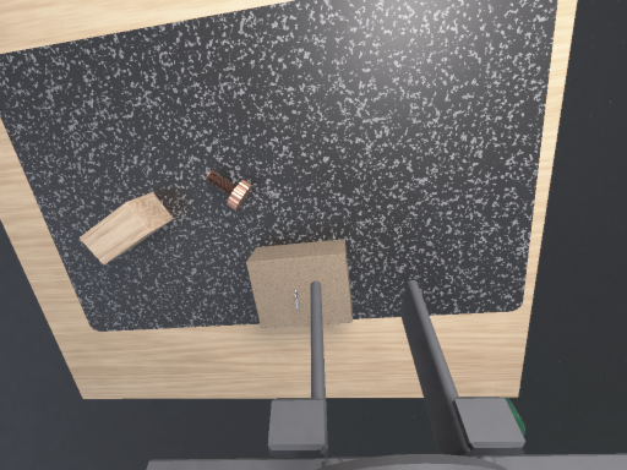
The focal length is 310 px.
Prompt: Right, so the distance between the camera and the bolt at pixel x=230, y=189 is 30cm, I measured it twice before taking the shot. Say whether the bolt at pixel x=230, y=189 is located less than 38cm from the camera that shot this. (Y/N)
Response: Y

